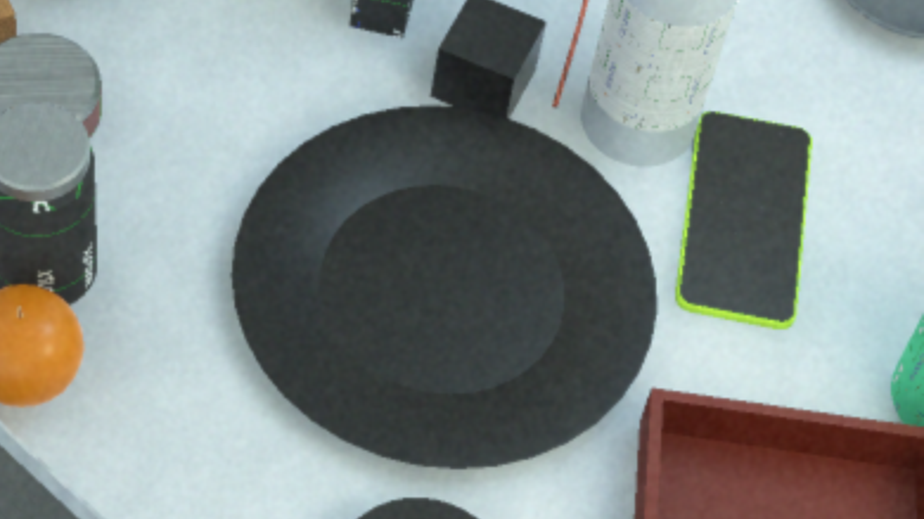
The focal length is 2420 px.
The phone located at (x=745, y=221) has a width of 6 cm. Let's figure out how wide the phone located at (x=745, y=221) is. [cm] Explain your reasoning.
Physical size ≈ 6.0 cm (your figure)
Answer: 6.0 cm
